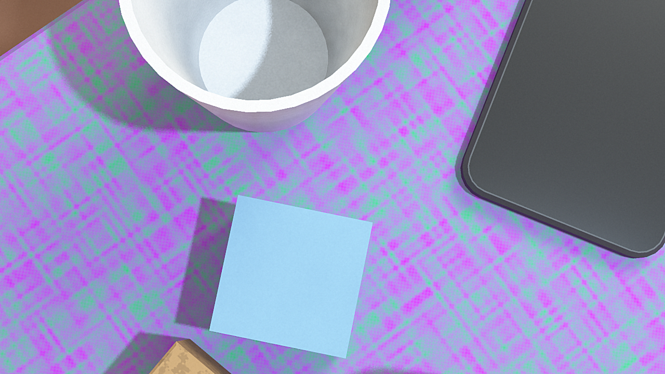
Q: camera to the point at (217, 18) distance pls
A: ~39.7 cm.
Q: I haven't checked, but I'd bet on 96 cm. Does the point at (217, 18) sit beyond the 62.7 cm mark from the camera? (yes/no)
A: No.
